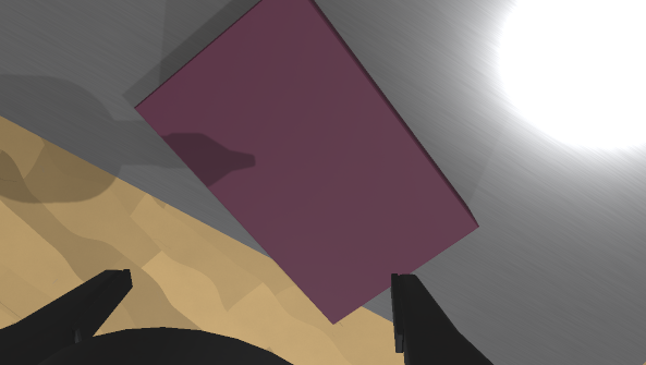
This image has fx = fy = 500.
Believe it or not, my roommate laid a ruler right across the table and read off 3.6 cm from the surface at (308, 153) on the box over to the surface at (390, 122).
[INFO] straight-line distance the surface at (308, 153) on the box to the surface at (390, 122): 3.6 cm
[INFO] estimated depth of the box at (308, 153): 20.8 cm
